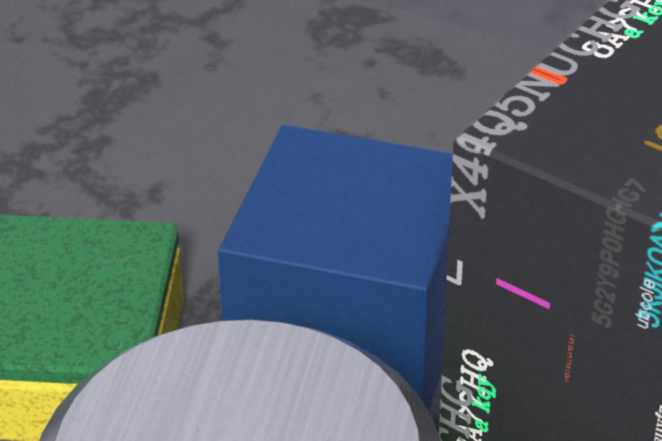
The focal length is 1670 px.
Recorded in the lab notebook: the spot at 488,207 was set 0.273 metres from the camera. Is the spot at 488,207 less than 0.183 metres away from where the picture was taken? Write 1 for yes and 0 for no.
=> 0
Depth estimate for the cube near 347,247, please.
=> 0.406 metres
